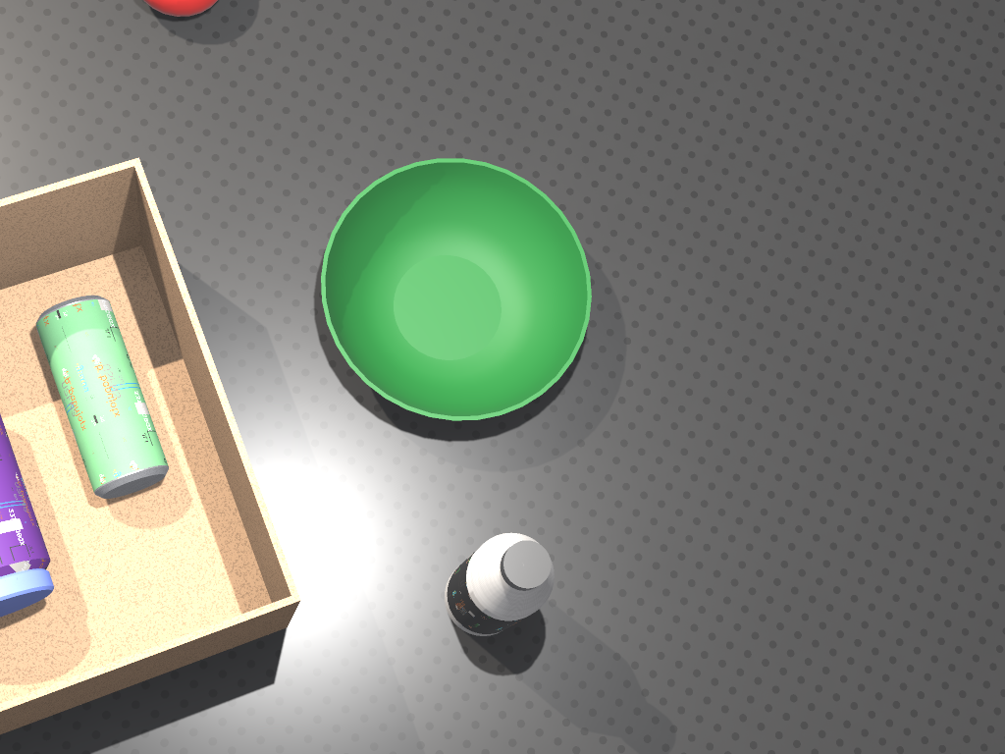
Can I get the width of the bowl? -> Around 19.2 cm
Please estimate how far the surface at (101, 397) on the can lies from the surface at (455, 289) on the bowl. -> Around 27.5 cm
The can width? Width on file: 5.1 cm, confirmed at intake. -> 5.1 cm
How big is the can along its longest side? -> Around 13.6 cm
